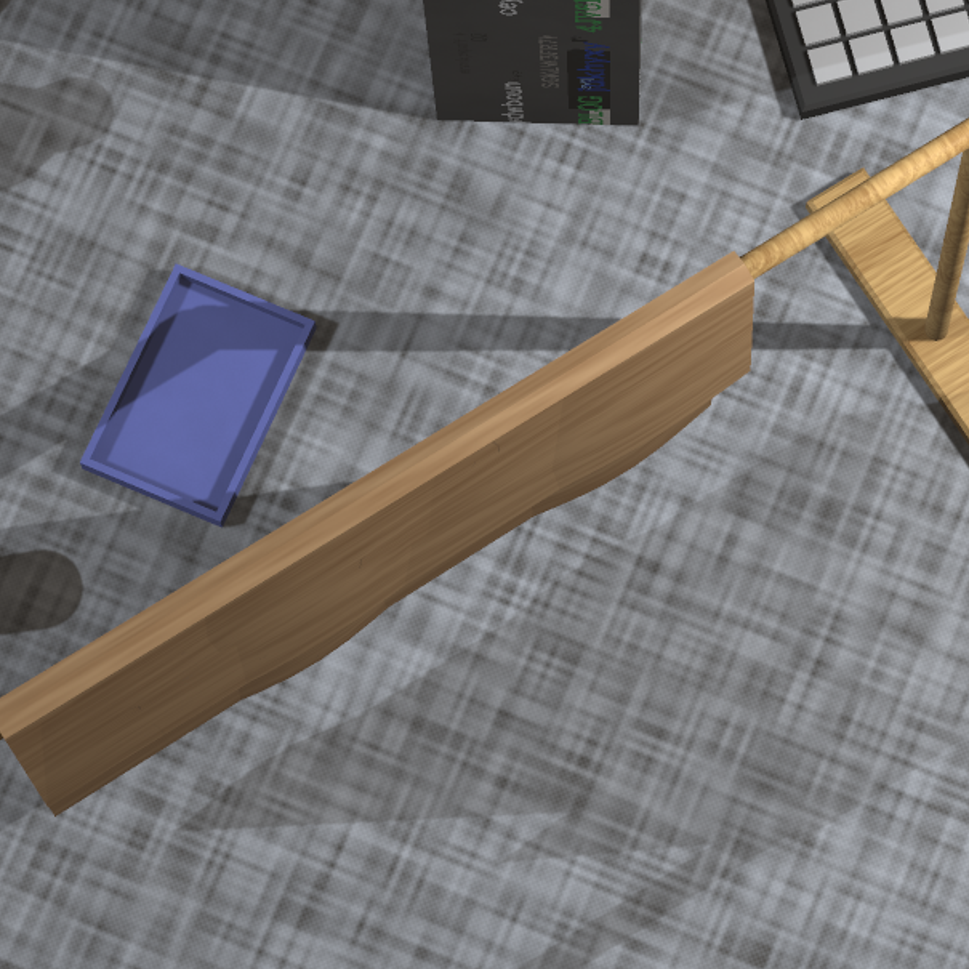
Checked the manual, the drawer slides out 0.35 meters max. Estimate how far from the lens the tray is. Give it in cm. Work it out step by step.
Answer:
Physical size ≈ 9.9 cm
Opposite edges: (150, 497), (245, 294)
Size in pixels = √((245 - 150)² + (497 - 294)²) = 224 px
Focal length ≈ 4450 px
Distance = focal length · physical size / size in pixels = 4450 · 9.9 / 224 = 196.7 cm
